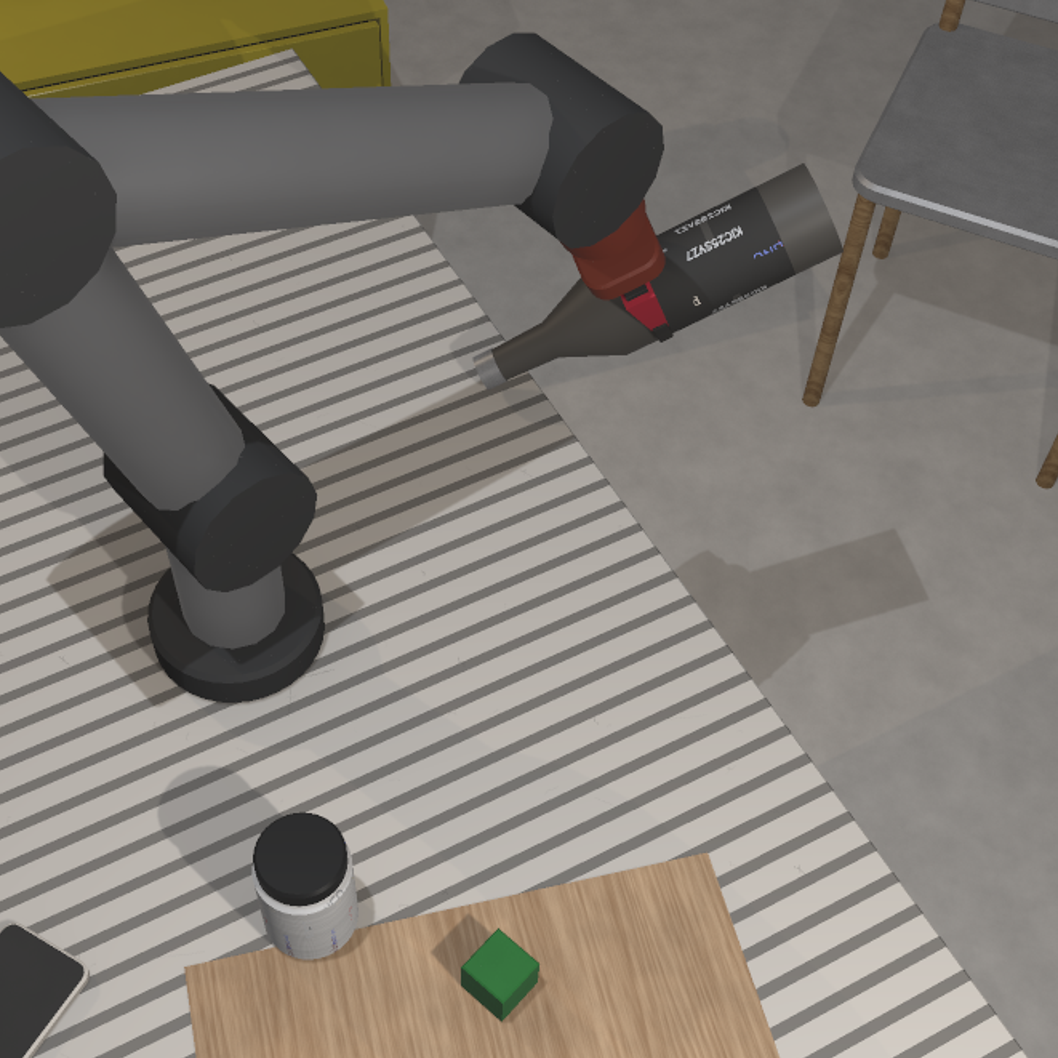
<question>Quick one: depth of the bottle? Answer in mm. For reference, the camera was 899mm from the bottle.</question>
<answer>899mm</answer>
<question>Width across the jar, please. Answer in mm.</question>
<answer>44mm</answer>
